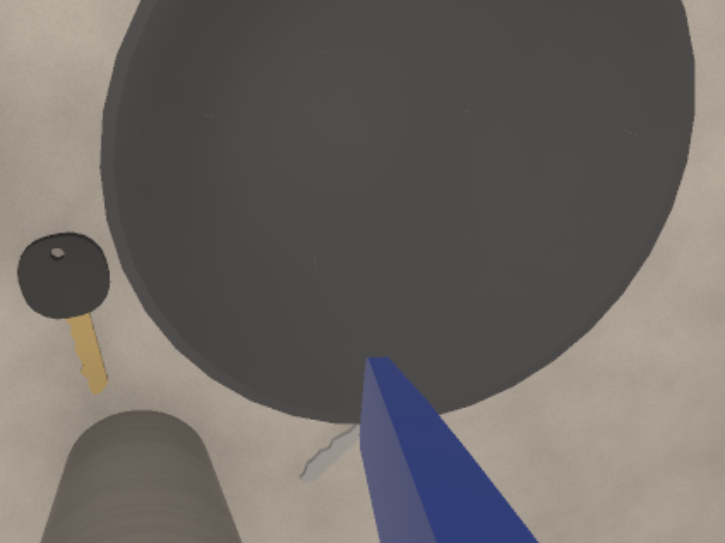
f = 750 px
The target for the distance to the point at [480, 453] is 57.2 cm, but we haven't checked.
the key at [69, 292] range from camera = 21.1 cm
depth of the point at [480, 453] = 28.3 cm
